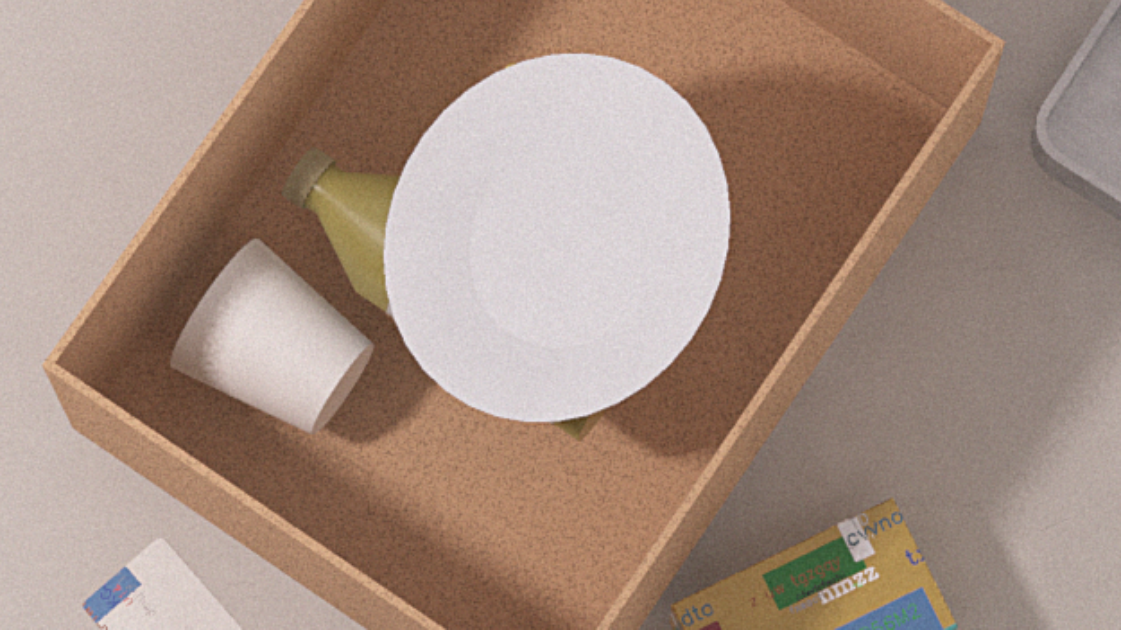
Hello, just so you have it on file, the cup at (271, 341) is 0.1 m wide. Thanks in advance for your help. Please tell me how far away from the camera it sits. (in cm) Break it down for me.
True span: about 10.0 cm (given)
Edge pixels: (205, 297), (349, 392)
Apparent span = sqrt((349 - 205)^2 + (392 - 297)^2) = 173 px
Focal length: about 5370 px
Distance = focal length * true span / apparent span = 5370 * 10.0 / 173 = 310.4 cm
